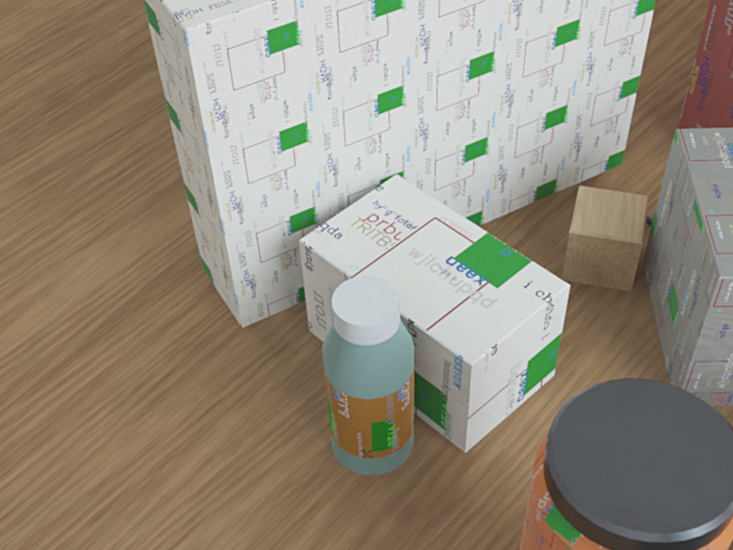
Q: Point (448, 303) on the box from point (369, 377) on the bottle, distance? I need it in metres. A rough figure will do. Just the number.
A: 0.06
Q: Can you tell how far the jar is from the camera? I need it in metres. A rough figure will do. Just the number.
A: 0.34
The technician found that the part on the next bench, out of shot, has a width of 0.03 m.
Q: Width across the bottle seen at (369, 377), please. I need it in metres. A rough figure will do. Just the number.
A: 0.04
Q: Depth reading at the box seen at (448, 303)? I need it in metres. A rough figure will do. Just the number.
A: 0.5
